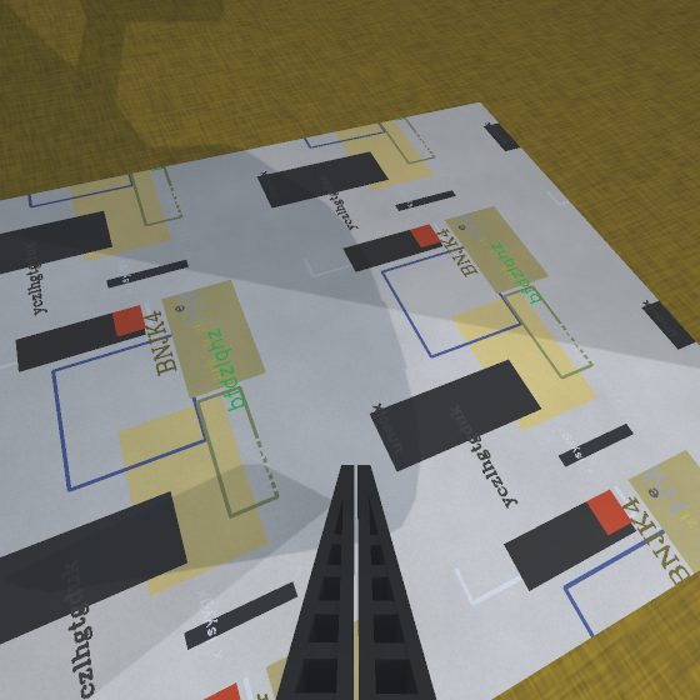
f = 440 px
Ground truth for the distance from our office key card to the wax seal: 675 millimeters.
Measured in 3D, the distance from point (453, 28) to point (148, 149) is 195 millimeters.
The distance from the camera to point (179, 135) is 196 millimeters.
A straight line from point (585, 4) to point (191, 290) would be 325 millimeters long.
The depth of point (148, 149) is 190 millimeters.
